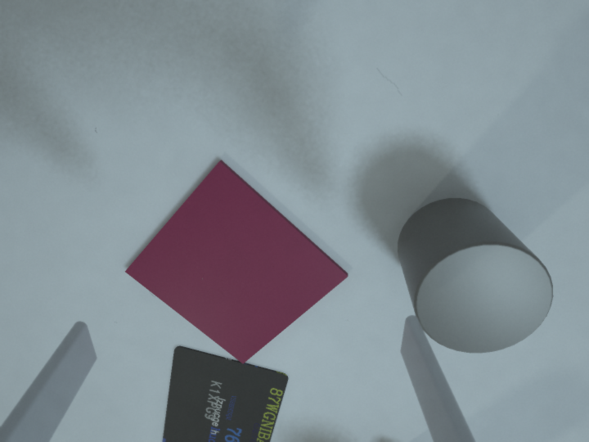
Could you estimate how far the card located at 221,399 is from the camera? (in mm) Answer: 185 mm or so.
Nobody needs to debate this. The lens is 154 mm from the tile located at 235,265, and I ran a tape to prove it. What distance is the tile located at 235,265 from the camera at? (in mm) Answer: 154 mm, going by the figure you gave.
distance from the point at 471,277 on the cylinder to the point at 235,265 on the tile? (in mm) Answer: 87 mm
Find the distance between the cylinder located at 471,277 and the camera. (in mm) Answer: Depth: 106 mm.
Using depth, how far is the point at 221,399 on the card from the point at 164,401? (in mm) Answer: 30 mm
